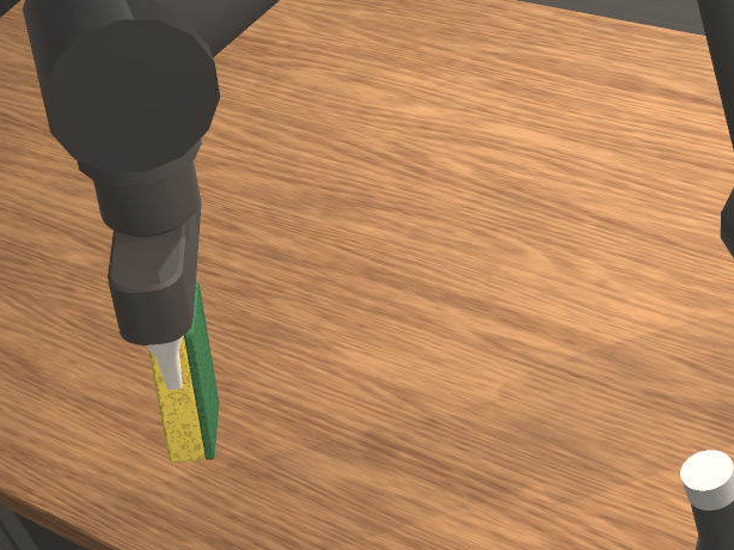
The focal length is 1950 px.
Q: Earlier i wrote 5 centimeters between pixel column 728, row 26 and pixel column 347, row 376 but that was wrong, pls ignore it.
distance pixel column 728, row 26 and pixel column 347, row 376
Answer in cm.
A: ~50.9 cm
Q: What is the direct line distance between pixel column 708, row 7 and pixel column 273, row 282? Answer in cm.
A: ~60.5 cm
